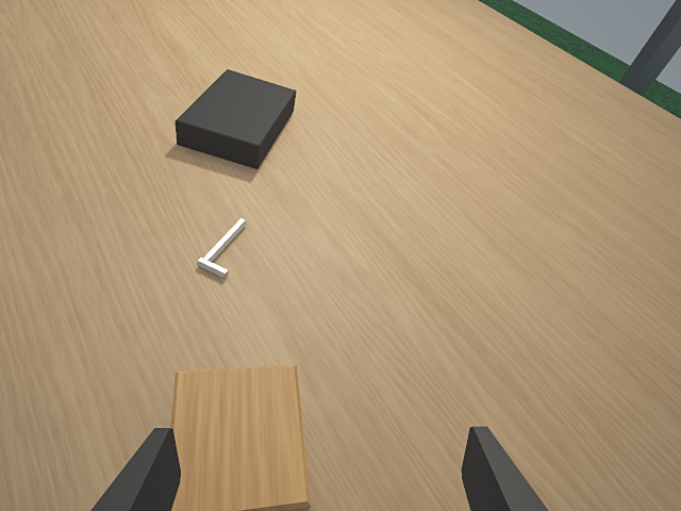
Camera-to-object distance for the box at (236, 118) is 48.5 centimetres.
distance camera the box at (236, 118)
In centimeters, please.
48.5
